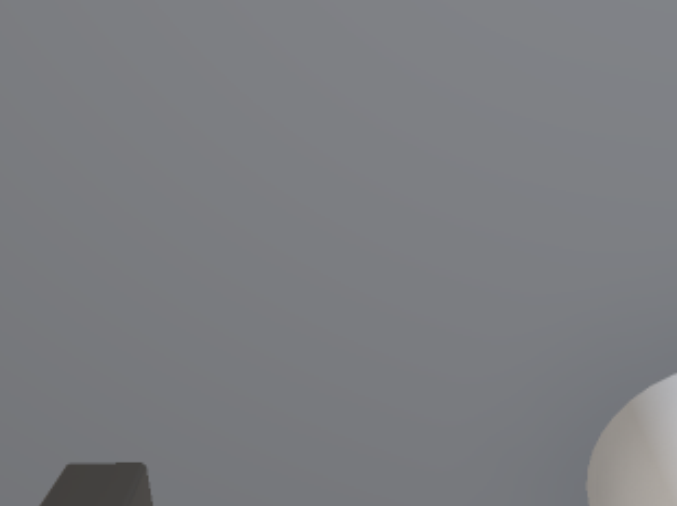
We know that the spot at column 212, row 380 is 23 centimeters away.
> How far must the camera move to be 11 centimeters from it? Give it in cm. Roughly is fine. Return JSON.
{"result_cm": 12}
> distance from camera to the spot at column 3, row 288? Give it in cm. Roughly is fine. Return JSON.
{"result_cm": 22}
